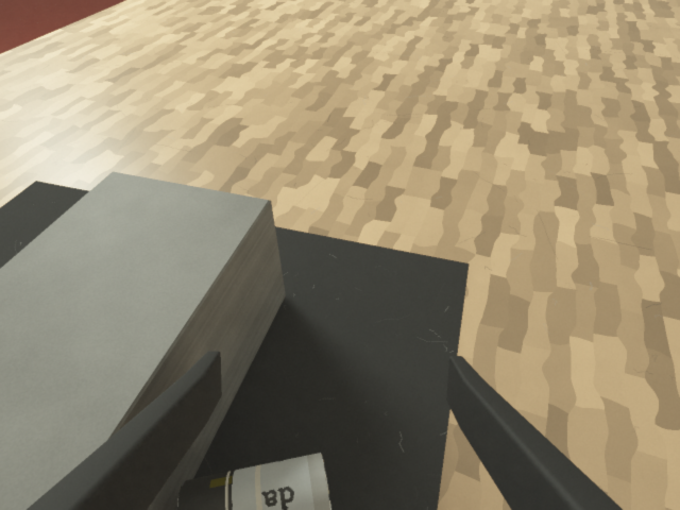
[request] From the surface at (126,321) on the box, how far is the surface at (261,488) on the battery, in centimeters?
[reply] About 7.2 centimeters, straight-line.
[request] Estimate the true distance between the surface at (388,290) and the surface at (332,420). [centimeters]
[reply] Around 8 centimeters, point to point.
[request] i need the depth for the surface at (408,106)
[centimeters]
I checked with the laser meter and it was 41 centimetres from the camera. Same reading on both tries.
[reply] 41 centimeters, as you mentioned.
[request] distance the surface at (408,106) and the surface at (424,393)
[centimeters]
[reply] I get 28.5 centimeters.
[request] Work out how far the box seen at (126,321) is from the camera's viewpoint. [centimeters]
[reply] The depth is 15.5 centimeters.
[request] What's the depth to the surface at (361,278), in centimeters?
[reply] 26 centimeters.
